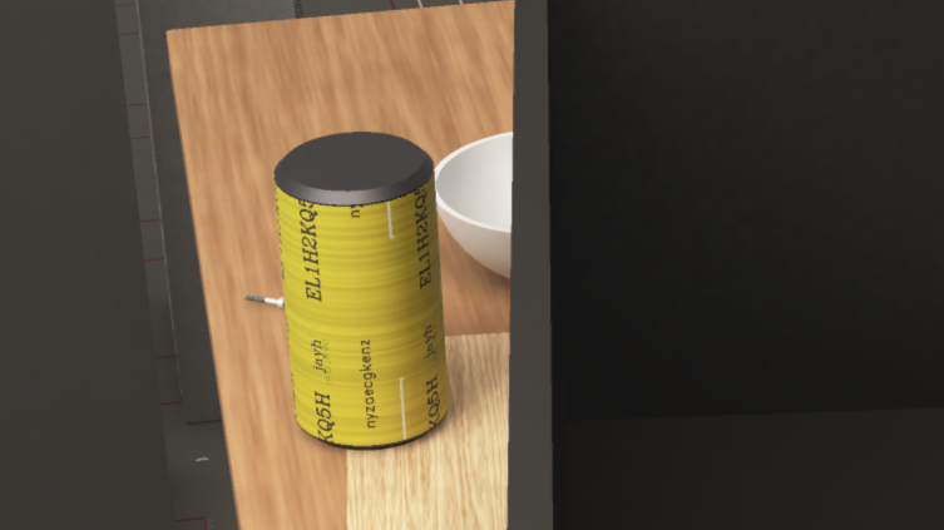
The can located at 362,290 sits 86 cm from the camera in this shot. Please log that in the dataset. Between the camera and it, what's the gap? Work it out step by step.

Depth = 86.0 cm (from the question)
So the depth is 86.0 cm.
